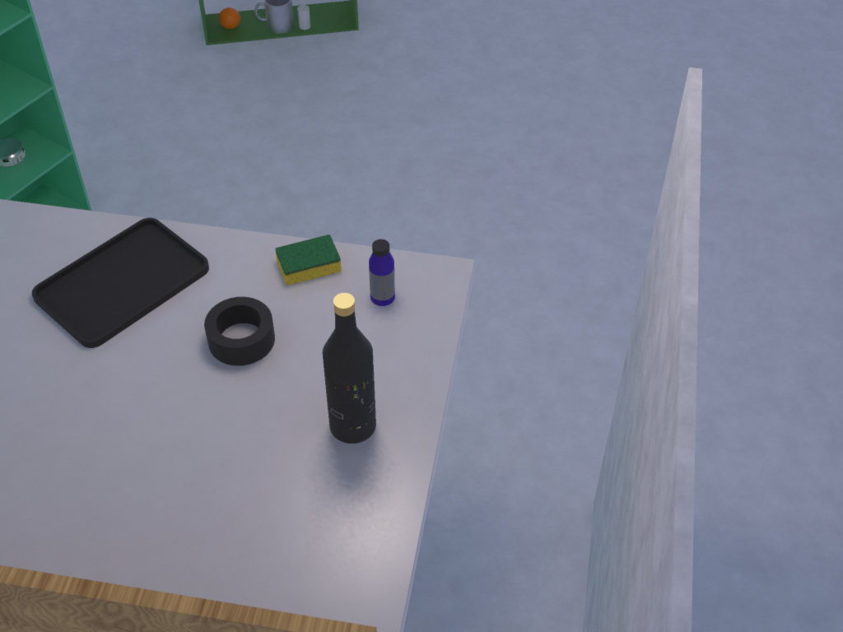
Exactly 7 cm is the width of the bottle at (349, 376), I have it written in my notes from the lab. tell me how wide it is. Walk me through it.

Real span = 7.0 cm, as given
There's nothing to calculate: the width is 7.0 cm.
